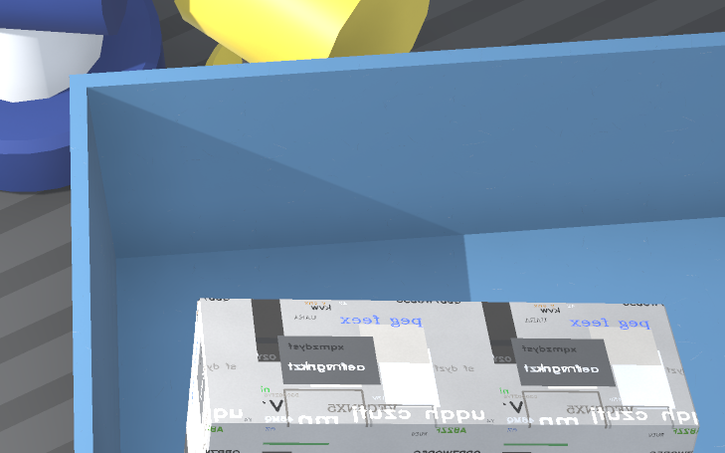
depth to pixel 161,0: 121.2 centimeters.
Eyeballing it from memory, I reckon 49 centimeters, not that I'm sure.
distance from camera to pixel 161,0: 121.2 centimeters.
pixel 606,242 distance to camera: 113.2 centimeters.
